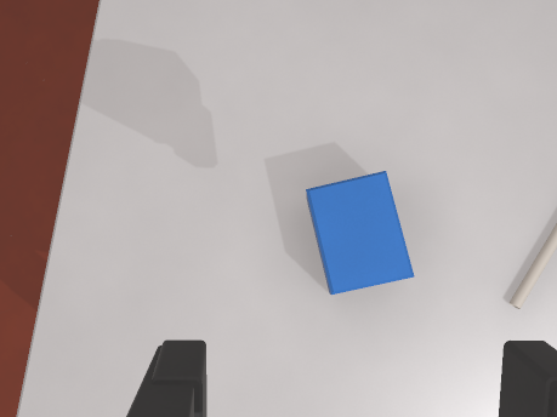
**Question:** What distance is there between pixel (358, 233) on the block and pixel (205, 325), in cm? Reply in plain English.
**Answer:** Pixel (358, 233) on the block and pixel (205, 325) are 8.9 cm apart.

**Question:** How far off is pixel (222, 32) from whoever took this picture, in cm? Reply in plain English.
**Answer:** Pixel (222, 32) has a depth from the camera of 30.7 cm.

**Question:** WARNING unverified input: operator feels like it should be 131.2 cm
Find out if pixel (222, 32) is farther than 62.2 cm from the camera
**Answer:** no

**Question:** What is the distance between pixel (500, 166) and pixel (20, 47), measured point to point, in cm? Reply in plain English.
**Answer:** Measured in 3D, the distance from pixel (500, 166) to pixel (20, 47) is 116.7 cm.

